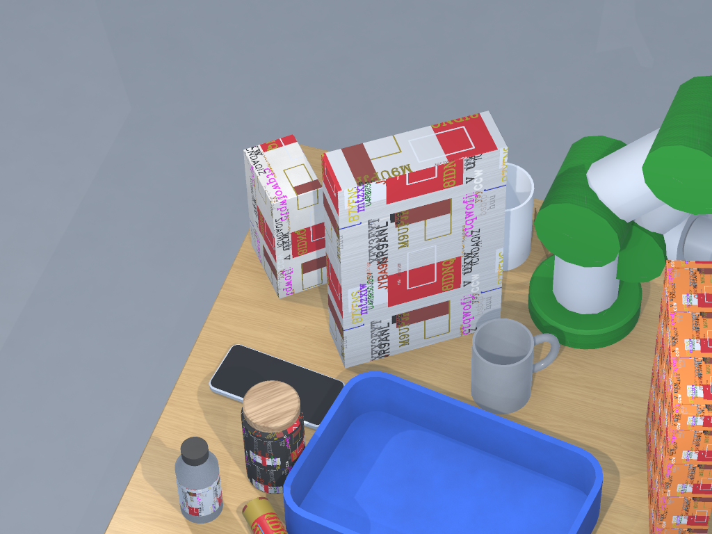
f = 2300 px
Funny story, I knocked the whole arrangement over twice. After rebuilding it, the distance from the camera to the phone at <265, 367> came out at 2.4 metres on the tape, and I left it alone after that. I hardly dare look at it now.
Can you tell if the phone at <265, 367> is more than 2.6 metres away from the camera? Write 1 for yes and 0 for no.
0
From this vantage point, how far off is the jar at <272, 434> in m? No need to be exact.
2.2
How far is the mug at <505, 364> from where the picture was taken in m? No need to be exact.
2.4
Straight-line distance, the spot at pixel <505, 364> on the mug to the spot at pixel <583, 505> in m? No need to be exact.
0.2
